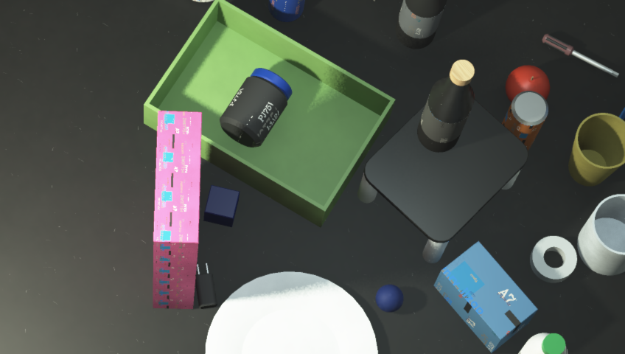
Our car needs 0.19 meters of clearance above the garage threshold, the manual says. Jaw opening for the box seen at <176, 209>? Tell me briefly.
The width across the box seen at <176, 209> works out to 0.06 meters.
